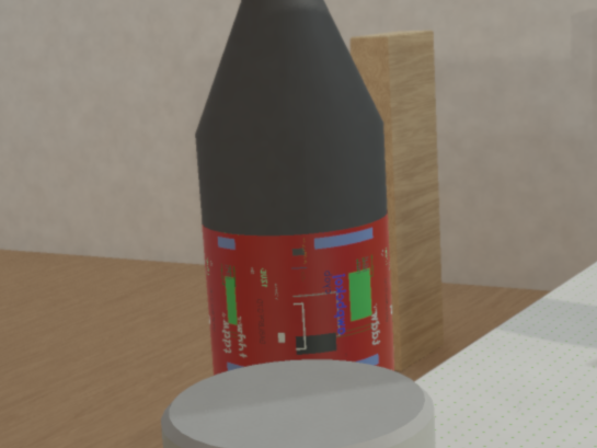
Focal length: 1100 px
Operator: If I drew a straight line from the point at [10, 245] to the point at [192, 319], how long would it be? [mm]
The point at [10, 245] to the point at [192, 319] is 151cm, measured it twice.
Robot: The straight-line distance between the point at [10, 245] and the point at [192, 319] is 1510mm.
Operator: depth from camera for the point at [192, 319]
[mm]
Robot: Seen from the camera, the point at [192, 319] lies at a depth of 3494mm.
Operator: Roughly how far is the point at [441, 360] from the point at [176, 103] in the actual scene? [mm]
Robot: The point at [441, 360] and the point at [176, 103] are 1656mm apart.
